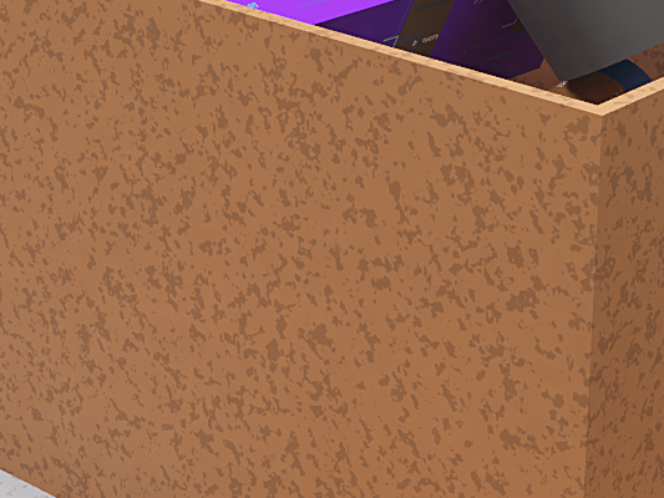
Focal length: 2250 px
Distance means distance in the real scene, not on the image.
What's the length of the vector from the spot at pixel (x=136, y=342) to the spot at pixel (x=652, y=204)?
About 22.5cm, straight-line.
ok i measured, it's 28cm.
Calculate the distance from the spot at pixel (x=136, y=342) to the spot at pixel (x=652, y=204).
It's 28cm, as stated.
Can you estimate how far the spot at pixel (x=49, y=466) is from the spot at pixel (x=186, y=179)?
20.3cm
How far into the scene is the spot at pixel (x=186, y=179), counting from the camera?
95.9cm from the camera.
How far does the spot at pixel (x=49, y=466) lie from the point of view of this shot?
That's 109.2cm.
